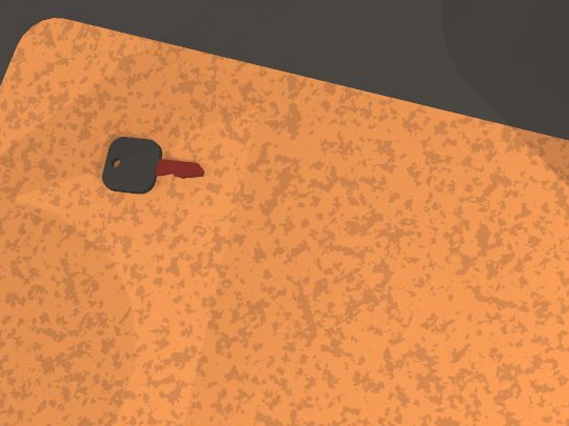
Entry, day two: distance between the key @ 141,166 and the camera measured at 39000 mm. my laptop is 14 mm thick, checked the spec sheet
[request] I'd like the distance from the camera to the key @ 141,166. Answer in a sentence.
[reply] It looks closer to 781 mm, so I'd double-check that 39000 mm.
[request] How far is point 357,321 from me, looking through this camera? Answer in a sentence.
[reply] It's about 733 mm away.
